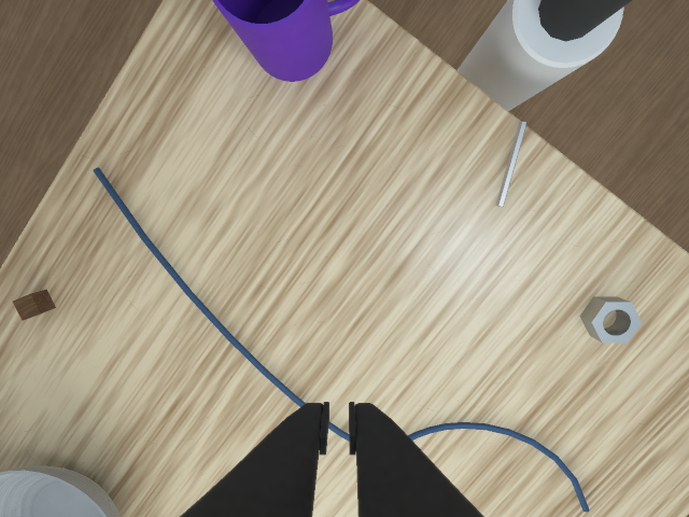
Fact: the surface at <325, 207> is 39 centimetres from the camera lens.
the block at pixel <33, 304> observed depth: 39 centimetres.
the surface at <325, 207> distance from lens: 39 centimetres.
